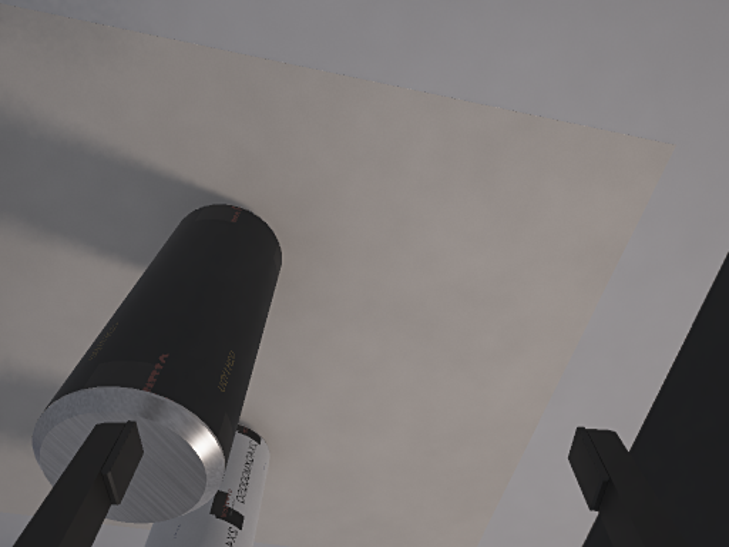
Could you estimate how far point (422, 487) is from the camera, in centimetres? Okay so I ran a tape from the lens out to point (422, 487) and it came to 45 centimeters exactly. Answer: 45 centimeters
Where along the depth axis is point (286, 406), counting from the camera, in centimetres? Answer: Around 40.4 centimeters
